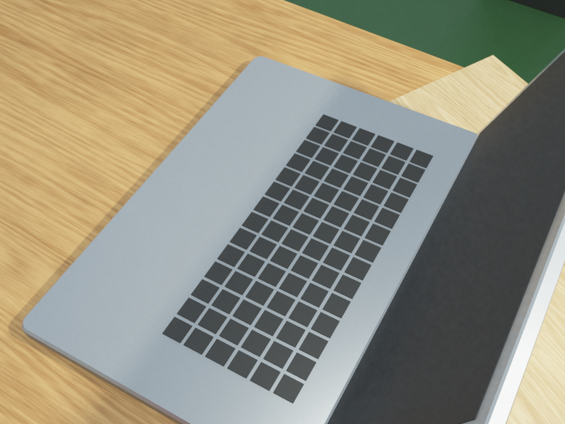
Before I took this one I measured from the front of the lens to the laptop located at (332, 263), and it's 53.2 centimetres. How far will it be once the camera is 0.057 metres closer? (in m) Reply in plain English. That would be 0.475 metres.
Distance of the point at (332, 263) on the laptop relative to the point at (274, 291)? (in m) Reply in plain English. It comes to 0.052 metres.
